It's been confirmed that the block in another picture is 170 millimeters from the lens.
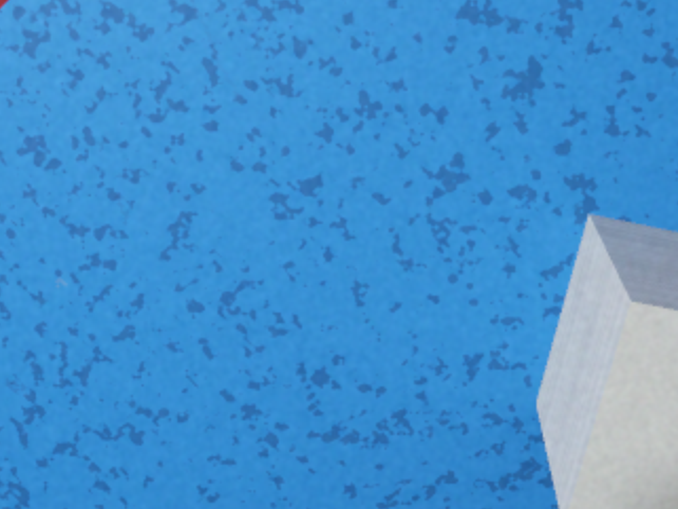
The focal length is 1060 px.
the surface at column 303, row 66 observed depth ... 167 millimeters
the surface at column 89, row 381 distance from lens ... 190 millimeters
